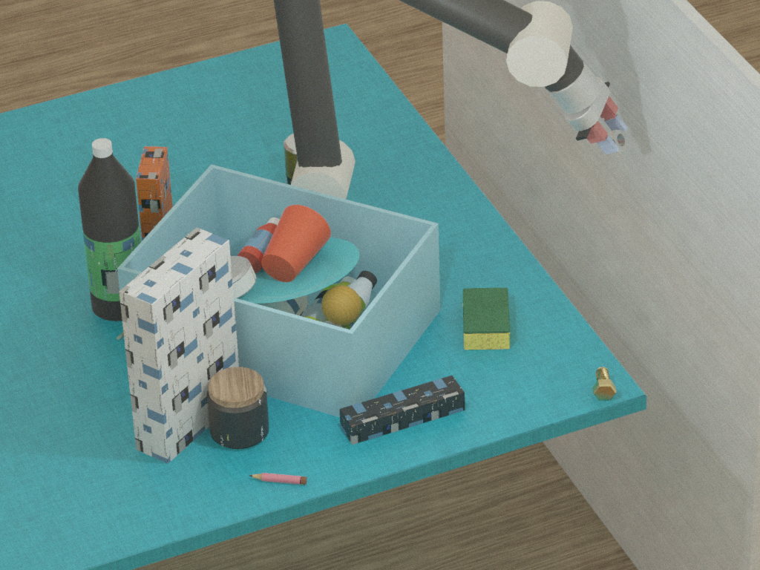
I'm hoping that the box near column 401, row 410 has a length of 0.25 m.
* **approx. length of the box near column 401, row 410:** 0.19 m
